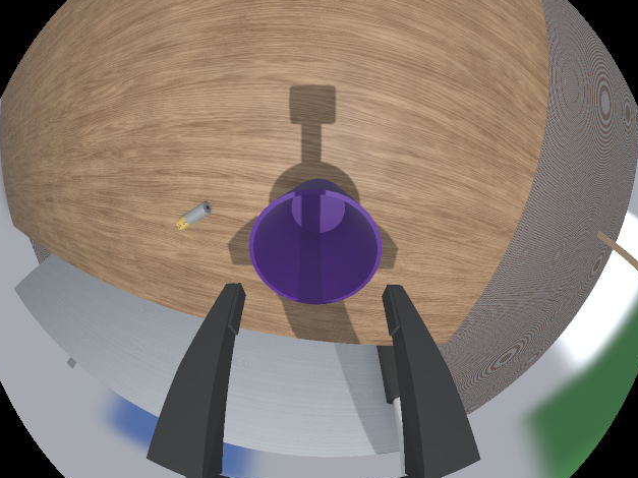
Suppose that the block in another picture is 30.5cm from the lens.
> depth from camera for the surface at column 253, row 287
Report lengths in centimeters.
27.5cm
